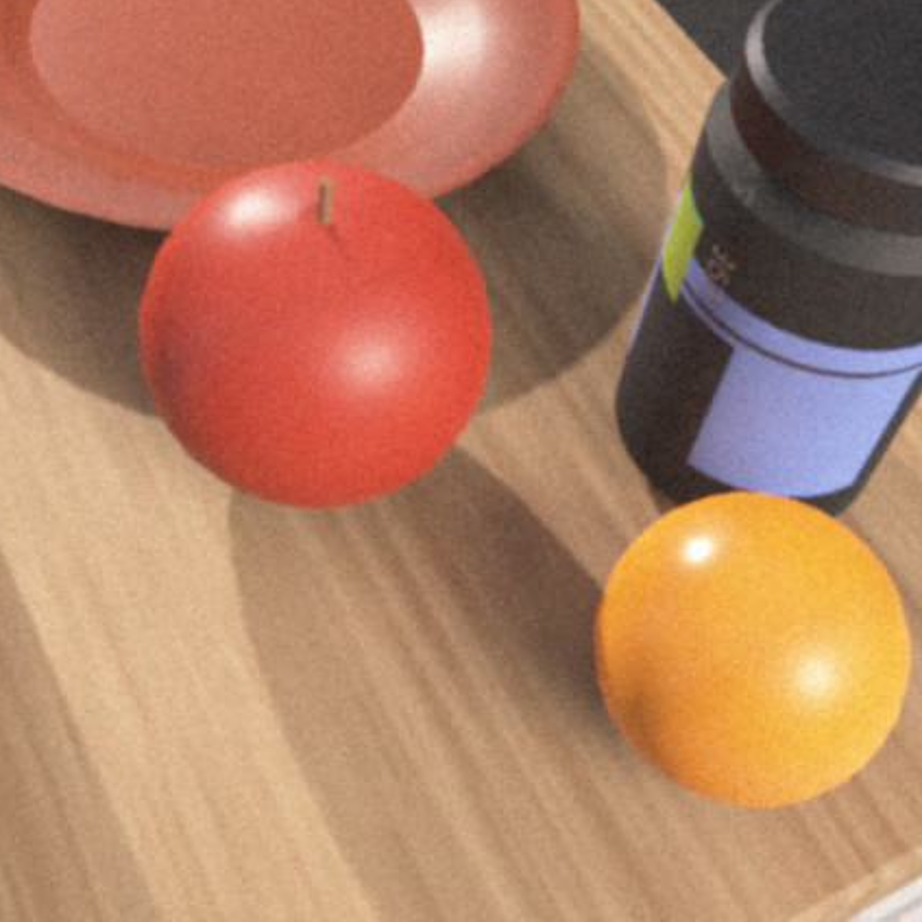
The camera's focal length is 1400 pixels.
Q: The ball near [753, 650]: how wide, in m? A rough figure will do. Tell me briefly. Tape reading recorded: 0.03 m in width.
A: 0.03 m
